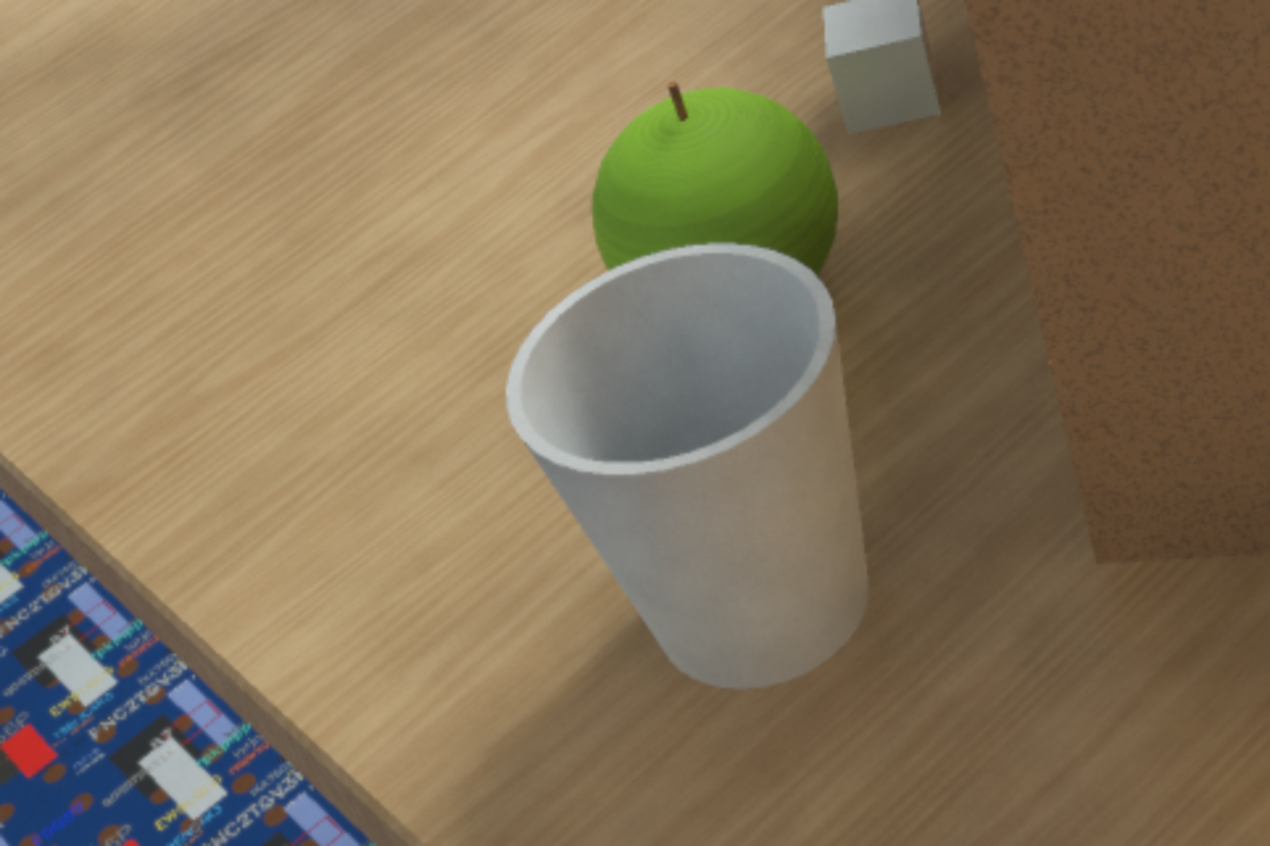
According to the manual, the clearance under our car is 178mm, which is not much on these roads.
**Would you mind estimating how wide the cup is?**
About 60mm

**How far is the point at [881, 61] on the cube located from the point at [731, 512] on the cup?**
About 210mm

